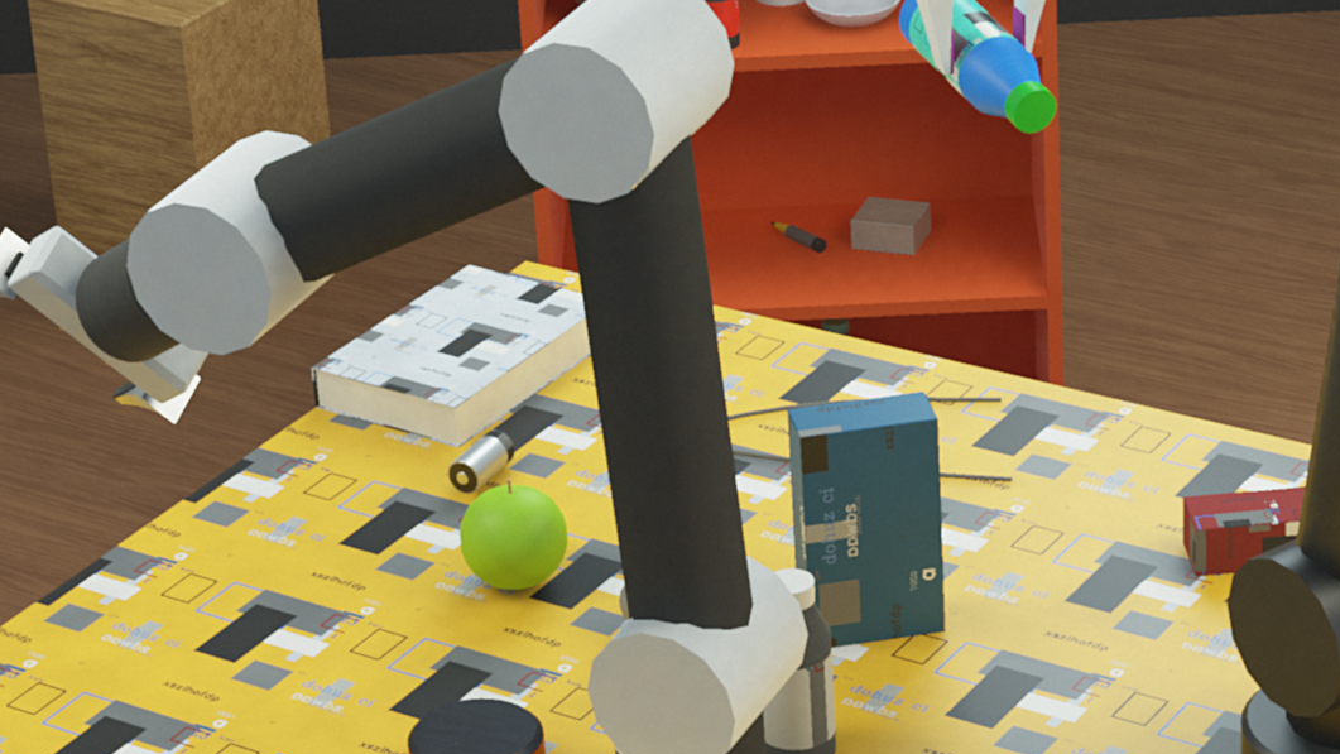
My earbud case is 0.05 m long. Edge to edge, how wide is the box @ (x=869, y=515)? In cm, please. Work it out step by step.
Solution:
Distance from the camera ≈ 277.3 cm
Opposite edges: (794, 523), (941, 516)
Apparent size = √((941 - 794)² + (523 - 516)²) = 147 px
Focal length ≈ 4320 px
Actual size = distance from the camera · apparent size / focal length = 277.3 · 147 / 4320 = 9.4 cm
